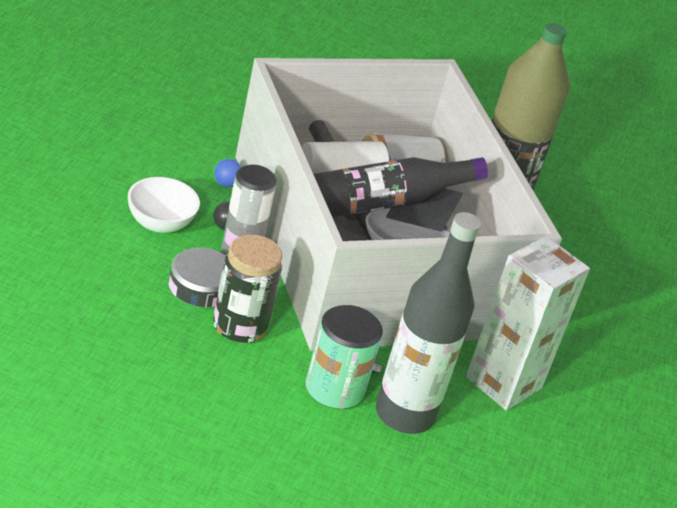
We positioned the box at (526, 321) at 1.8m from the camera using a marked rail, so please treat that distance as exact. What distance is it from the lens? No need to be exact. 1.8m
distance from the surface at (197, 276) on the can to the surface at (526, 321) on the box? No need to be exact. 0.4m
